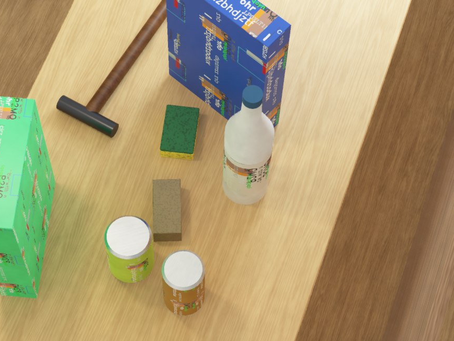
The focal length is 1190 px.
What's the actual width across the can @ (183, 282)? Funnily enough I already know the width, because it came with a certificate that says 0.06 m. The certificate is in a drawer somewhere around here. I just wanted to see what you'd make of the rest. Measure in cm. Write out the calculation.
Physical size ~ 6.0 cm (from the question)
There's nothing to calculate: the width is 6.0 cm.
